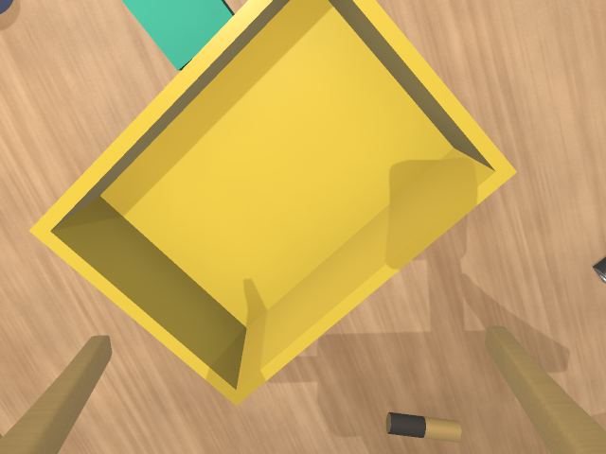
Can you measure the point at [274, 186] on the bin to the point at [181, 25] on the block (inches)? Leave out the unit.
4
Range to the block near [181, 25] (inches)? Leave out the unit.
9.9
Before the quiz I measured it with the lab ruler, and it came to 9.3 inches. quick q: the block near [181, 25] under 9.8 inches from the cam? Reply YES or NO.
YES
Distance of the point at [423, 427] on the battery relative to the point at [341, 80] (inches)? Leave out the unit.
8.7
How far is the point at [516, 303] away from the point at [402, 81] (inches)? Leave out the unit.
6.2
